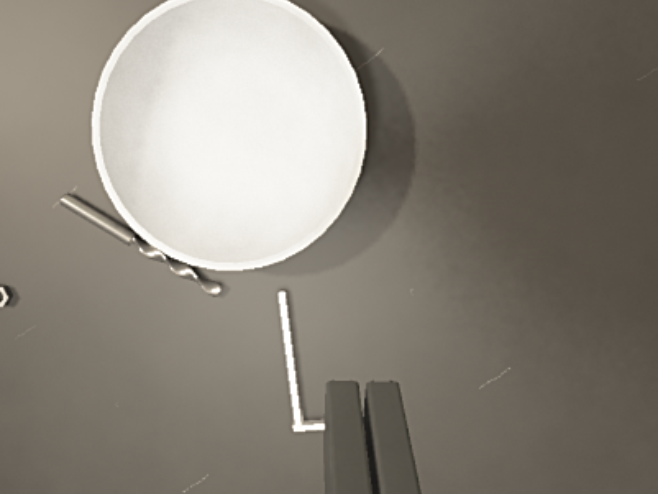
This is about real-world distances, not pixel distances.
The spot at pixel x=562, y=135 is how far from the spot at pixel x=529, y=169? 19 mm or so.
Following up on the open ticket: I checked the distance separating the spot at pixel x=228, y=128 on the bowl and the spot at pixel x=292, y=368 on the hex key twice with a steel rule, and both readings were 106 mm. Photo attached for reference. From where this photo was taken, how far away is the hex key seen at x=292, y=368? 262 mm.
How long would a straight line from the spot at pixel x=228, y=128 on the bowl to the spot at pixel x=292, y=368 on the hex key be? It comes to 106 mm.
